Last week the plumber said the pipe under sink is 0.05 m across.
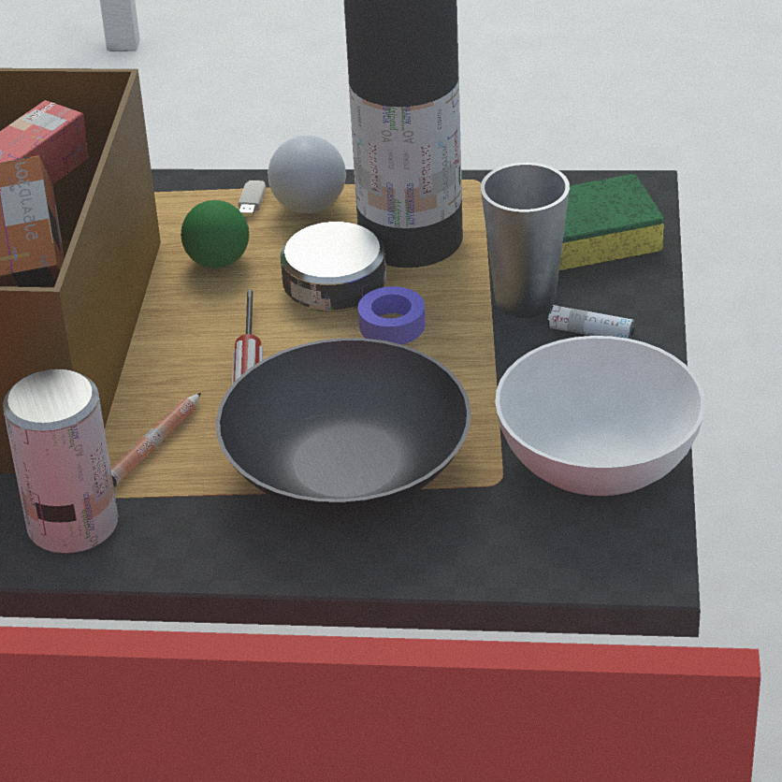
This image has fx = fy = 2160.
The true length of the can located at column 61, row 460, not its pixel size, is 0.13 m.
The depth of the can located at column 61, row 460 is 1.48 m.
